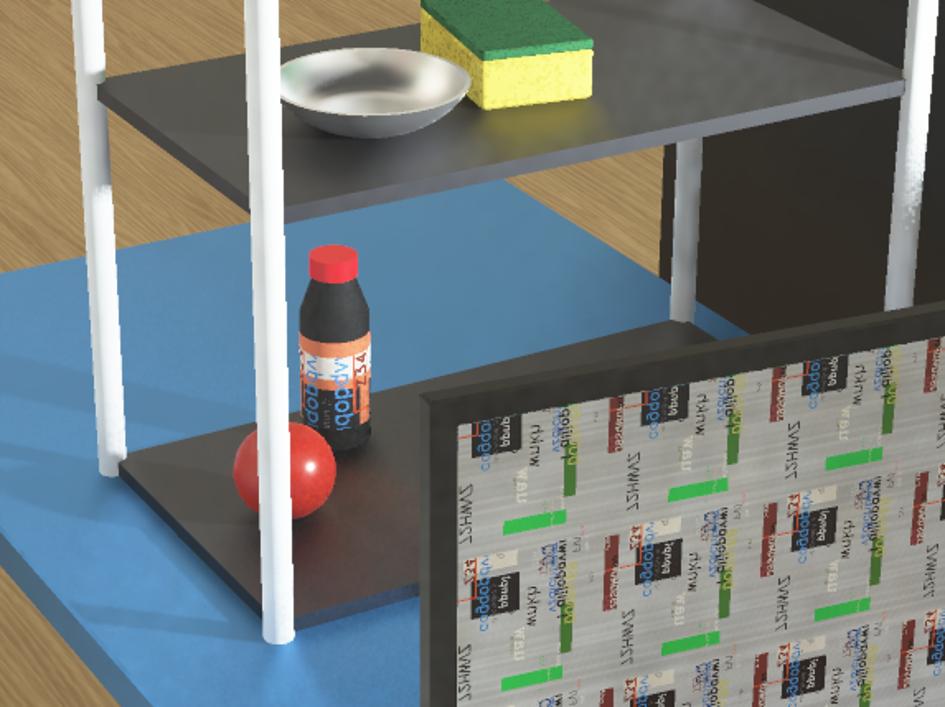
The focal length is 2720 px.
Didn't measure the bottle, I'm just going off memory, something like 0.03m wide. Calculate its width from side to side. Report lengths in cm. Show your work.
Distance from the camera ≈ 170.1 cm
Endpoints: (301, 348), (368, 346)
Span in pixels = √((368 − 301)² + (348 − 346)²) = 67 px
Physical span = distance from the camera × span in pixels / focal length = 170.1 × 67 / 2720 = 4.2 cm
